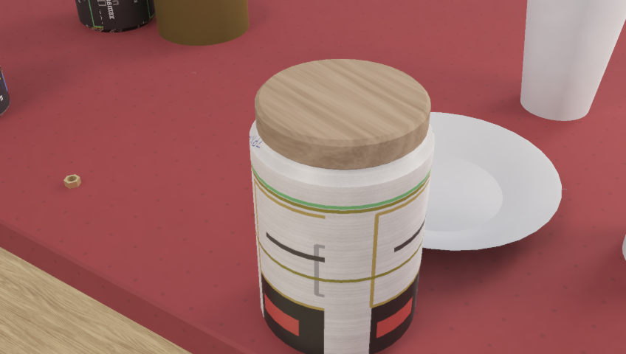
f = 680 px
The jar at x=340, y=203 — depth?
around 288 mm
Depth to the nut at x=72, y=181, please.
around 476 mm
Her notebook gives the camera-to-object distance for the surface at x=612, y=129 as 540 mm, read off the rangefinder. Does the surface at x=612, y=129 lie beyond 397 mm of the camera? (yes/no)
yes
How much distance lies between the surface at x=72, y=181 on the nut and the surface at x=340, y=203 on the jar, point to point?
around 261 mm
